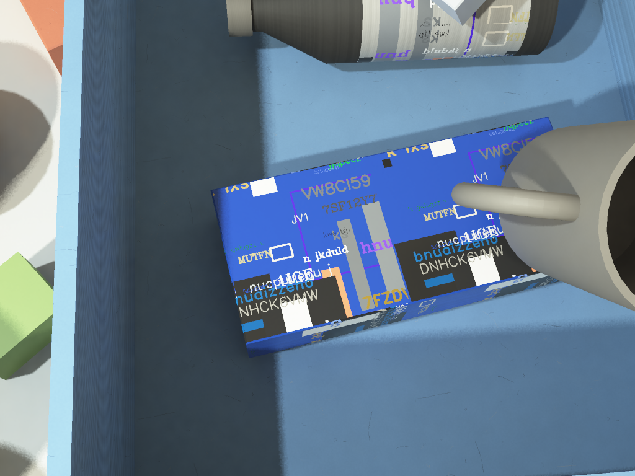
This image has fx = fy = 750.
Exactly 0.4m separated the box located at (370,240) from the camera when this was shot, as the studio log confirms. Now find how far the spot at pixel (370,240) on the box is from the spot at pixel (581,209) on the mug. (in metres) 0.132
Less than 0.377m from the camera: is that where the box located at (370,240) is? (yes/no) No.
